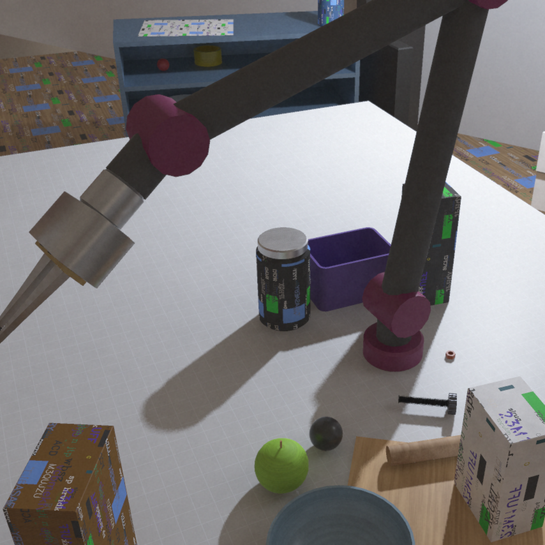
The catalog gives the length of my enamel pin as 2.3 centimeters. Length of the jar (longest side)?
close to 16 centimeters
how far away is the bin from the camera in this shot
Approximately 117.5 centimeters.
